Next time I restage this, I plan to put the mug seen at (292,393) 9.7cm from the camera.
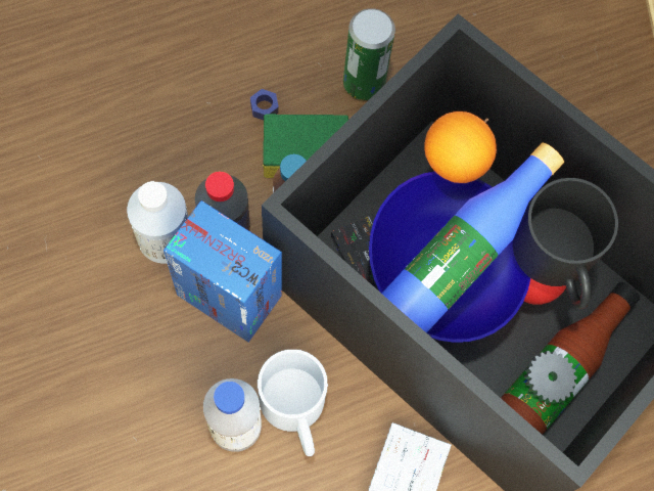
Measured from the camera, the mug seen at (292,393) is 121.1cm away.
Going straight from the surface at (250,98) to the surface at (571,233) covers 42.3cm.
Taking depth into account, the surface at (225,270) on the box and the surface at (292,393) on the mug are 19.4cm apart.
